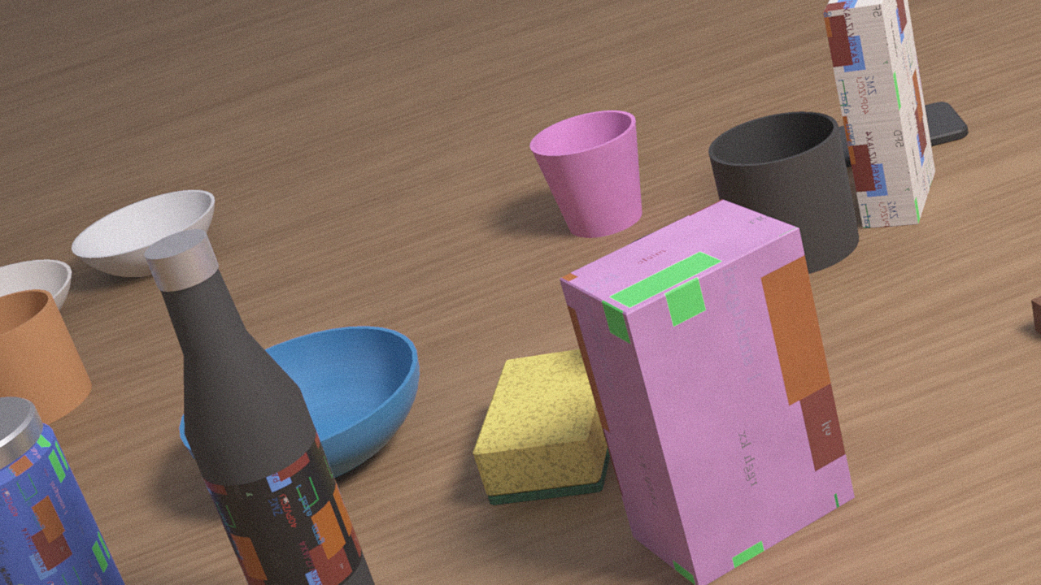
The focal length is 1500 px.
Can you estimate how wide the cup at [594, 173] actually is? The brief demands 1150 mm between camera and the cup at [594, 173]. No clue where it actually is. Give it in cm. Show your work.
Distance from the camera ≈ 114.1 cm
Edge pixels: (547, 184), (637, 166)
Apparent span = √((637 − 547)² + (184 − 166)²) = 92 px
Real span = distance from the camera × apparent span / focal length = 114.1 × 92 / 1500 = 7.0 cm
